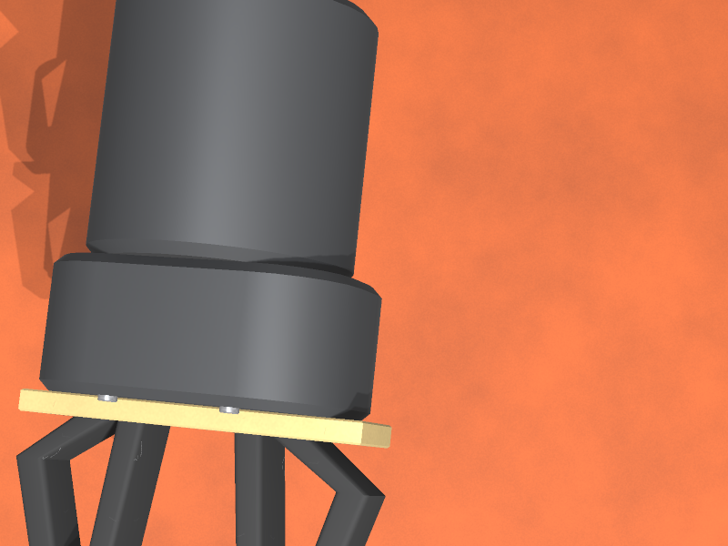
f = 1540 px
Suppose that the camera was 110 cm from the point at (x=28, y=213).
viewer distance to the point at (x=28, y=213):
110 cm
